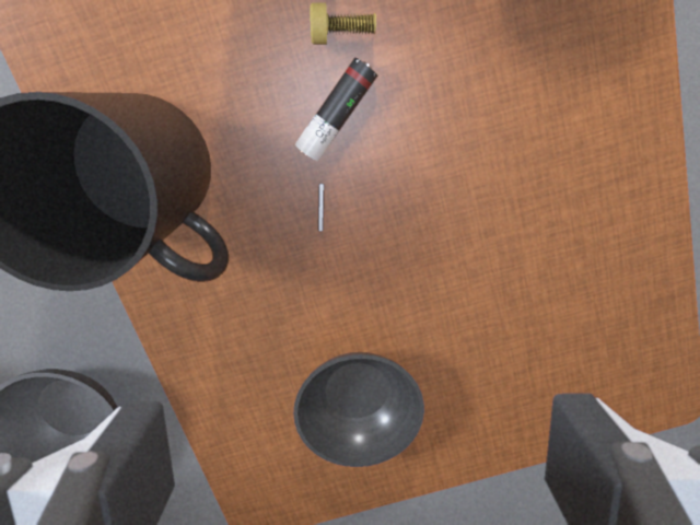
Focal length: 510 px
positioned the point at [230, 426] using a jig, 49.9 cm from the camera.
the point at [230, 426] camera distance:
49.9 cm
